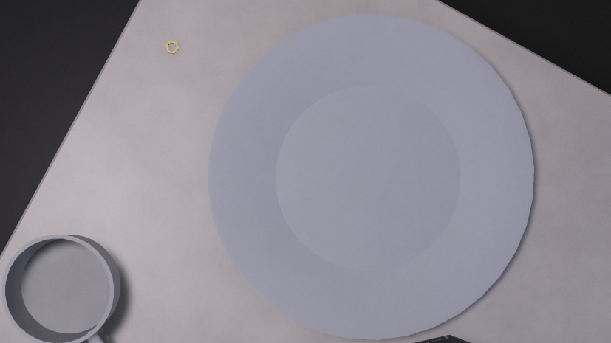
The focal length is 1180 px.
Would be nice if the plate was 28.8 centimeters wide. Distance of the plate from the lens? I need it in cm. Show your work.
True span ≈ 25.8 cm
Endpoints: (210, 198), (531, 154)
Span in pixels = sqrt((531 - 210)^2 + (198 - 154)^2) = 324 px
Distance from the camera = focal length * true span / span in pixels = 1180 * 25.8 / 324 = 94.0 cm
